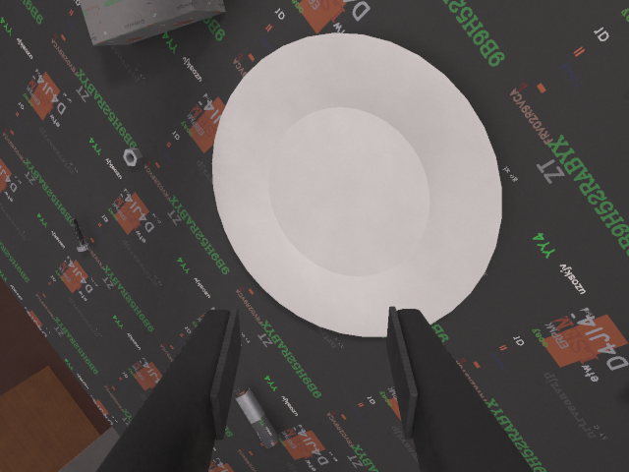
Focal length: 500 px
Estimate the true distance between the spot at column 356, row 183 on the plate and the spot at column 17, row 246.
497 millimetres
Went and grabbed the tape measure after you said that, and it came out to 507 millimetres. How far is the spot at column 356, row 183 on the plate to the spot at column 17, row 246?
507 millimetres
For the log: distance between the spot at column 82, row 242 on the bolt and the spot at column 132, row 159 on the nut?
143 millimetres
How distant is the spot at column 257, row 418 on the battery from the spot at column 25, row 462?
2383 millimetres
